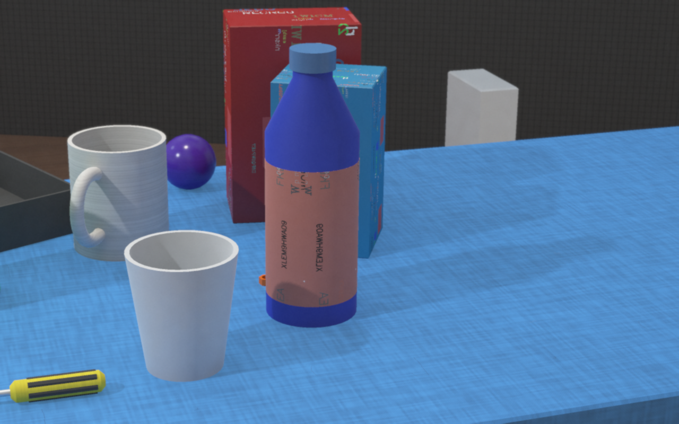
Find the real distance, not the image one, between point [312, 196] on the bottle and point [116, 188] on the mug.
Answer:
18.7 cm
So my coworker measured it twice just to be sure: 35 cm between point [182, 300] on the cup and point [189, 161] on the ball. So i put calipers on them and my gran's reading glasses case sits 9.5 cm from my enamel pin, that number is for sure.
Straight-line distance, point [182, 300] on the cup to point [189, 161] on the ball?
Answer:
35 cm
